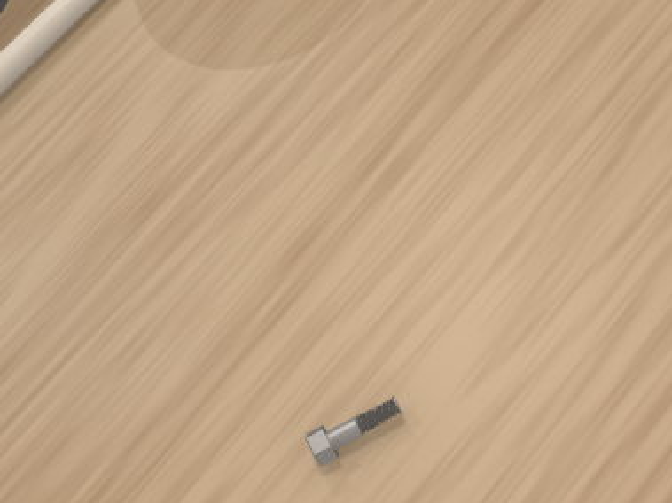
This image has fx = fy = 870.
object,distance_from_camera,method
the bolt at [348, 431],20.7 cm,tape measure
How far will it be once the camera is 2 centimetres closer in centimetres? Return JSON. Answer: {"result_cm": 18.7}
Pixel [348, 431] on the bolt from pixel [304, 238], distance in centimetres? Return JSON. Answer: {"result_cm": 5.7}
